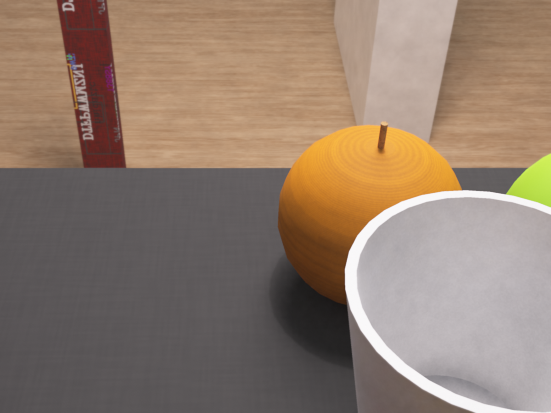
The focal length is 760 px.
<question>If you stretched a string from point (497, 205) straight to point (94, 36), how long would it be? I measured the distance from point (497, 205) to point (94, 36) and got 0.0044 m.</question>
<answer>I think there's been a mix-up: it looks like 1.186 m, not 0.0044 m.</answer>
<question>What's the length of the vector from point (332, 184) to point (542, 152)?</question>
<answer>Estimated: 1.602 m.</answer>
